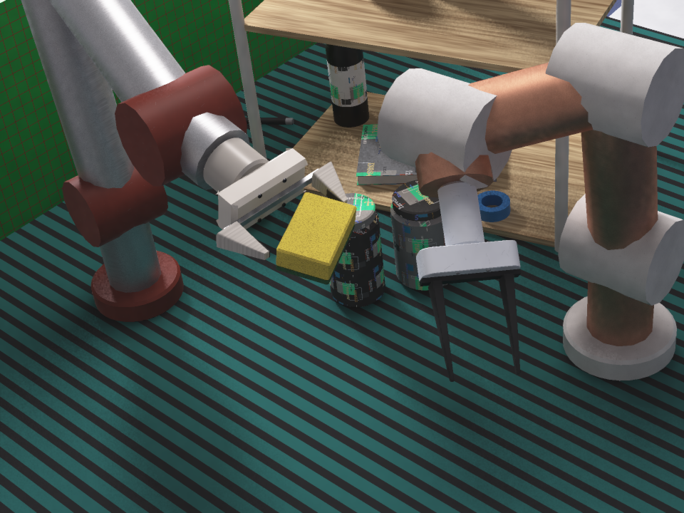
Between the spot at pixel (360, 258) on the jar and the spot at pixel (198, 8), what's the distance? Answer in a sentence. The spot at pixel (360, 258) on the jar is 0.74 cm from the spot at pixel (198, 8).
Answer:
Roughly 0.74 metres. The 0.74 cm figure must have the wrong number or unit.
